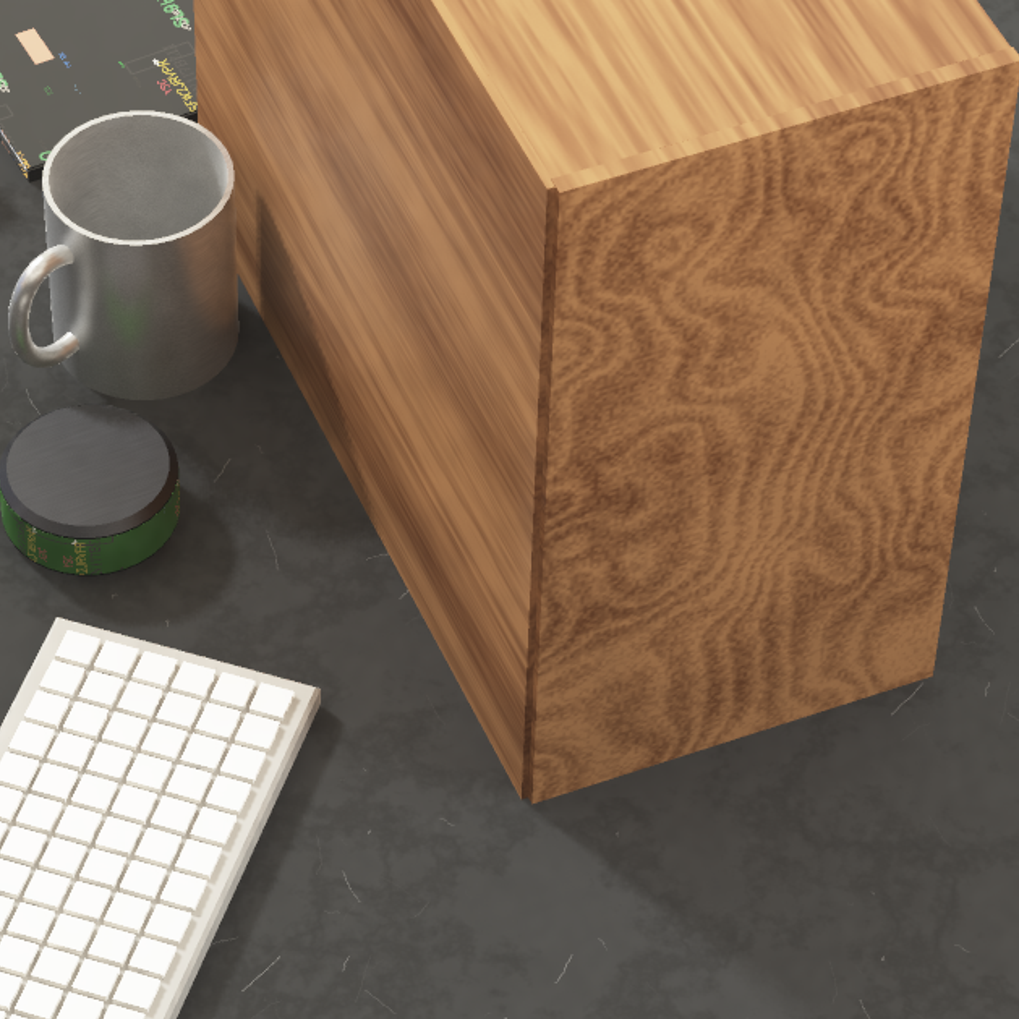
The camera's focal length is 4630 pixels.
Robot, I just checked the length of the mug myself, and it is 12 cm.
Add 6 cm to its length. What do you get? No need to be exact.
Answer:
18 cm
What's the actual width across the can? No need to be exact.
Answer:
7 cm
